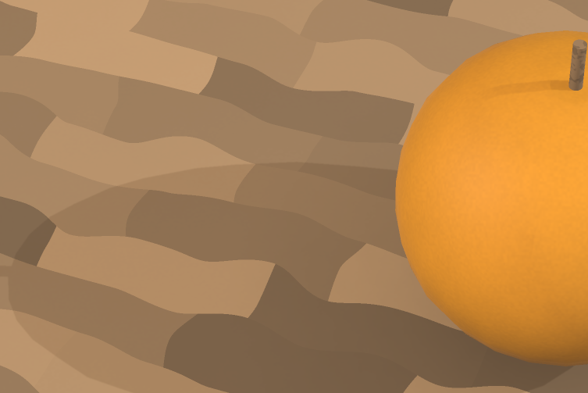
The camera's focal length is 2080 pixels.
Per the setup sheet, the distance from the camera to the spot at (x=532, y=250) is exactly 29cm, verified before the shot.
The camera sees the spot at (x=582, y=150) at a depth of 28.9cm.
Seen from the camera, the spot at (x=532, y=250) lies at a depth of 29cm.
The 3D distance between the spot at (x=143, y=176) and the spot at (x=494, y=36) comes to 7cm.
